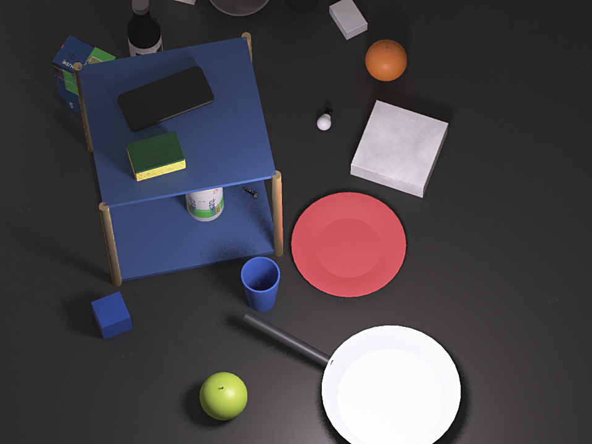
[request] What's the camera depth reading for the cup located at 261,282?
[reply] 449 cm
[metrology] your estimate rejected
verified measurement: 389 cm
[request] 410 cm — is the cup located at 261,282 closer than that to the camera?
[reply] yes
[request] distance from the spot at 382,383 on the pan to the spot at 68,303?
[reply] 50 cm
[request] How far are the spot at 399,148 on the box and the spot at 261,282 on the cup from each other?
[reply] 31 cm
